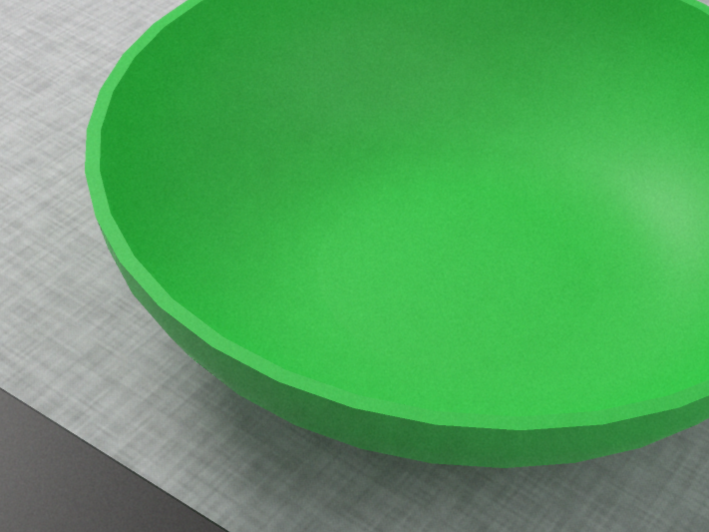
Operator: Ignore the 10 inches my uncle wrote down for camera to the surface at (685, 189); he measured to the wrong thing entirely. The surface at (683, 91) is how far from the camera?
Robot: Approx. 12.7 inches.
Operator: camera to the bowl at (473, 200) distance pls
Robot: Approx. 12.7 inches.
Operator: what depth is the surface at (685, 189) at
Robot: Approx. 12.3 inches.
